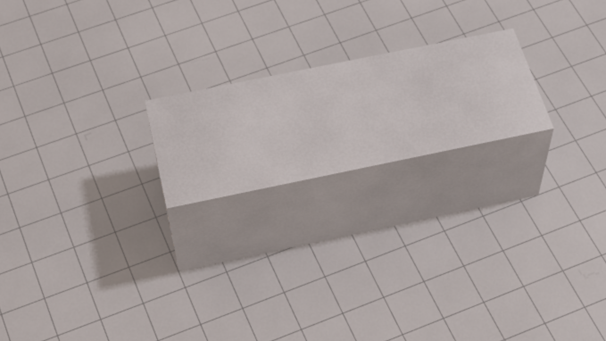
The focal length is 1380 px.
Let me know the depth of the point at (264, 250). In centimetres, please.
About 53.6 centimeters from the camera.
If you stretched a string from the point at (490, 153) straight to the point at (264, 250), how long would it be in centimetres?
They're about 9.5 centimeters apart.
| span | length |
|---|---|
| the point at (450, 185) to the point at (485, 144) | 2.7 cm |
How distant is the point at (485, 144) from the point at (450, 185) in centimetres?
According to the information above, 2.7 centimeters.
